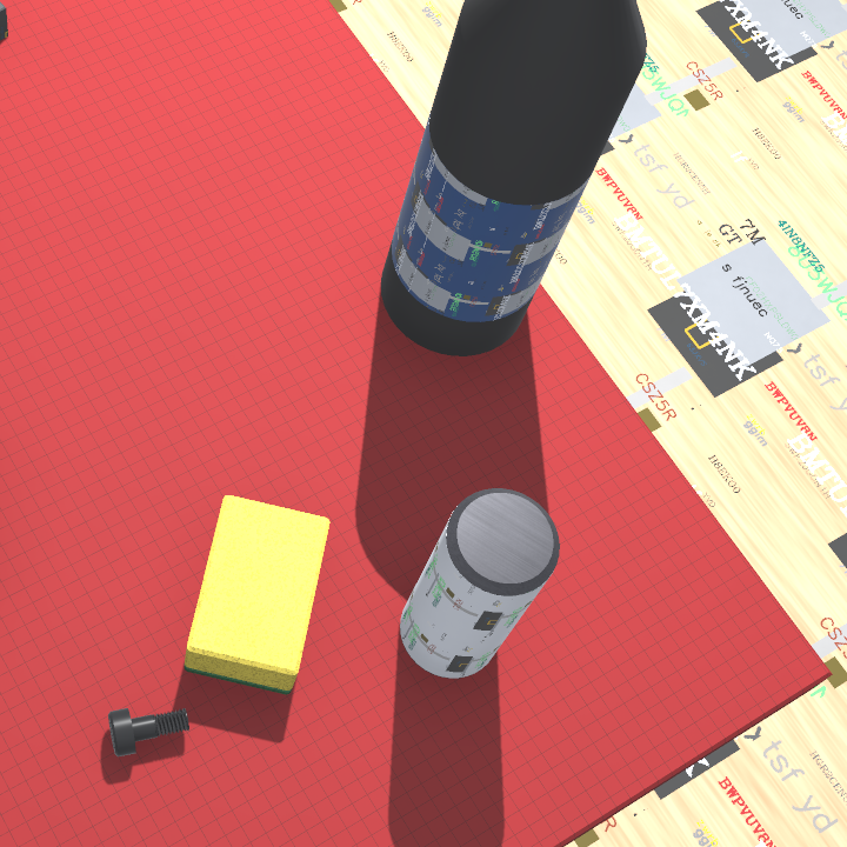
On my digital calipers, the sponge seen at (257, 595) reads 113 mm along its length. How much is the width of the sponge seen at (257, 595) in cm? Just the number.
6.8
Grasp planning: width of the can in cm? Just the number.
6.1
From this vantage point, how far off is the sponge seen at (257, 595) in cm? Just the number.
96.1
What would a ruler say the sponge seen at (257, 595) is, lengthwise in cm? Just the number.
11.3
